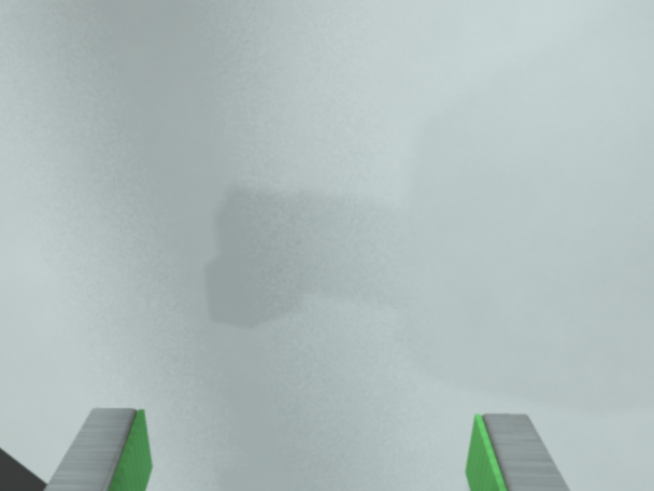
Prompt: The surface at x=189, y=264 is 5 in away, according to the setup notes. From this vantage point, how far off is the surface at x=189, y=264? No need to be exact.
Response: The stated value is 5 in.

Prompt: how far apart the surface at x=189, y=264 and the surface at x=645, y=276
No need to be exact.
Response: 3 in

